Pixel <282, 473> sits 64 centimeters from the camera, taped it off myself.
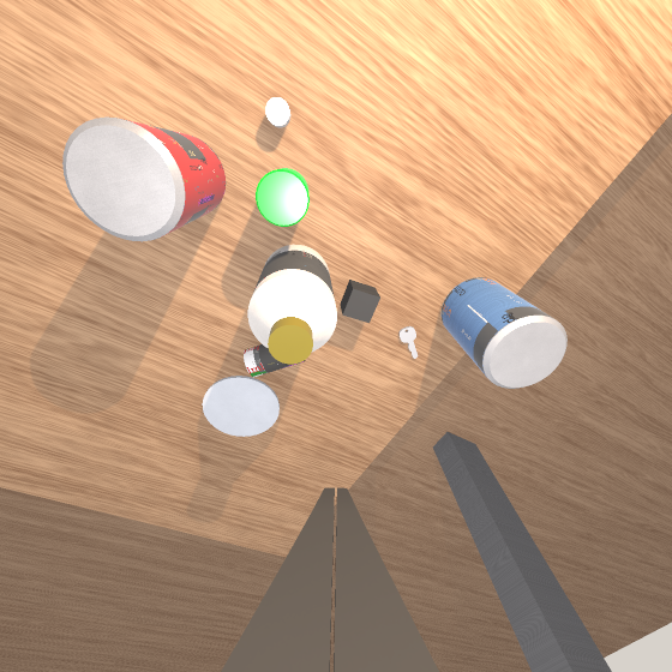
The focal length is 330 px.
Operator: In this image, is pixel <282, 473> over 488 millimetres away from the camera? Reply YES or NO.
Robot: YES.
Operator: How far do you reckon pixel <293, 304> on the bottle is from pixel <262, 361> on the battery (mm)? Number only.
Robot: 188
